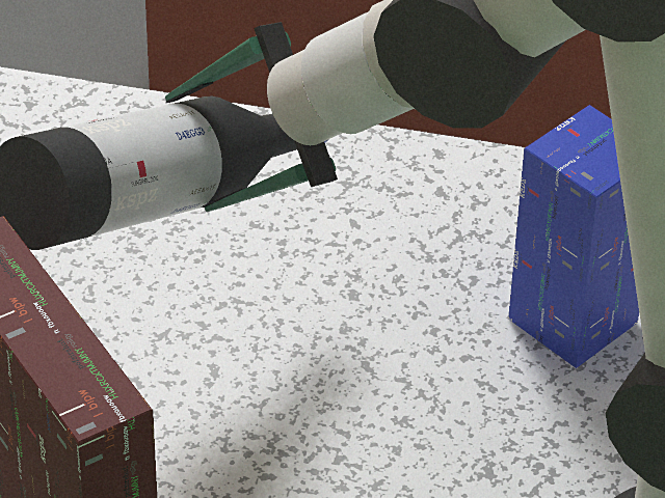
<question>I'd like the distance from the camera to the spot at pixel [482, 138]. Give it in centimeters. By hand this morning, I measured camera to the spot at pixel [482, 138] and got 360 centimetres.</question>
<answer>360 centimetres</answer>
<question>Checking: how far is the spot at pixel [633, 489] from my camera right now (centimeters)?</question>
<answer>approx. 204 centimetres</answer>
